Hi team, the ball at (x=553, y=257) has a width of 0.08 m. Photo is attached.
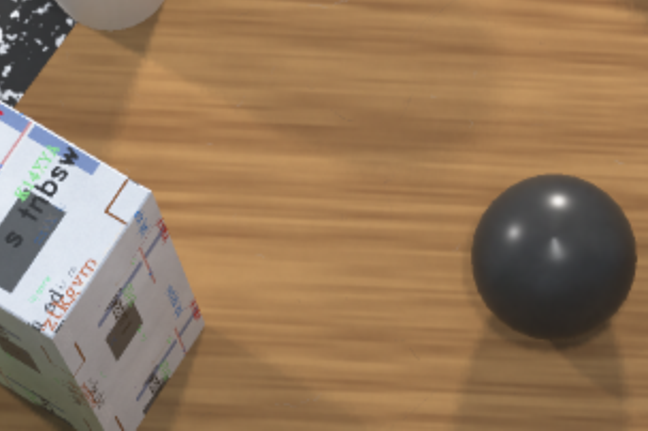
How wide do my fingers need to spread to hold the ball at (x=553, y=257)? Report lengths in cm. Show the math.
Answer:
Physical size = 8.0 cm (your figure)
So the width is 8.0 cm.
